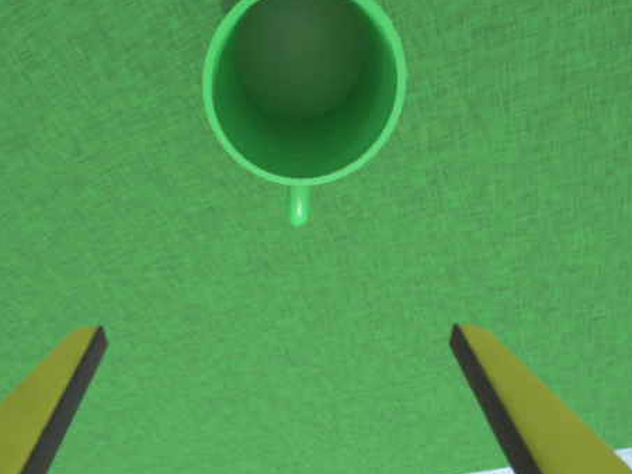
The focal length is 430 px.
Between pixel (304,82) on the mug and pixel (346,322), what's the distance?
Approximately 18.4 cm
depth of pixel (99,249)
Approximately 29.2 cm
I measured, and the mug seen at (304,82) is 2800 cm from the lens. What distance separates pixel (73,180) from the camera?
Approximately 26.3 cm
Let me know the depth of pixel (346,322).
Approximately 33.7 cm
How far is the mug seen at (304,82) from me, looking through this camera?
2800 cm can't be right. It looks like about 23.7 cm.
